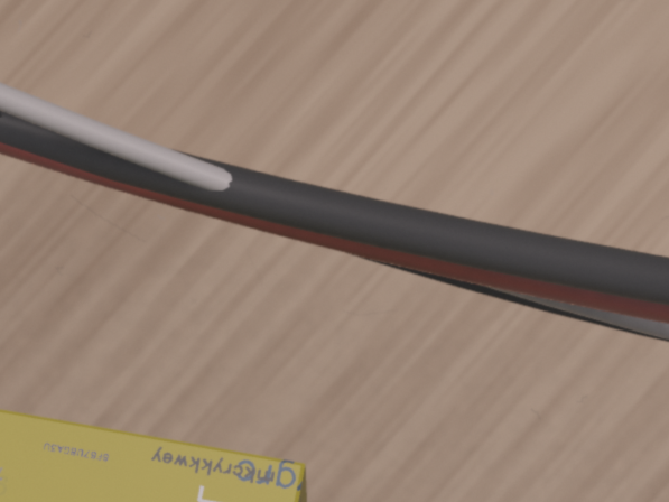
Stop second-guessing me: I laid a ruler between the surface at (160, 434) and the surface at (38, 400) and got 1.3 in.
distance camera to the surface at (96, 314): 48.9 in
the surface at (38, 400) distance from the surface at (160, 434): 1.3 in
